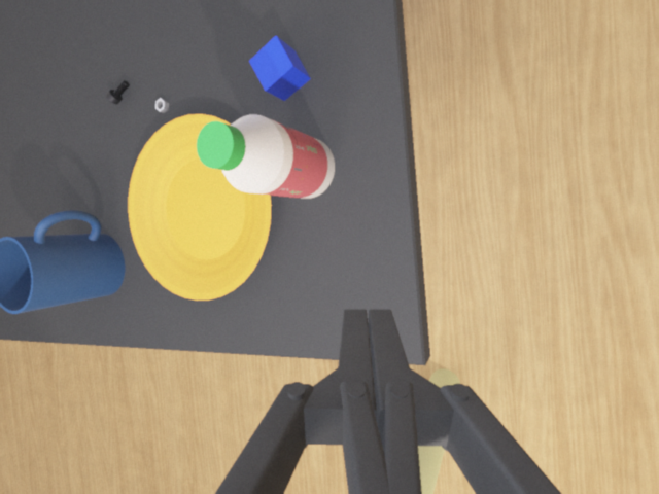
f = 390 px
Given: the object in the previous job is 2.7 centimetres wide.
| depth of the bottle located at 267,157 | 26.5 centimetres |
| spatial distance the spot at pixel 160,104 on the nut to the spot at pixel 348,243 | 27 centimetres |
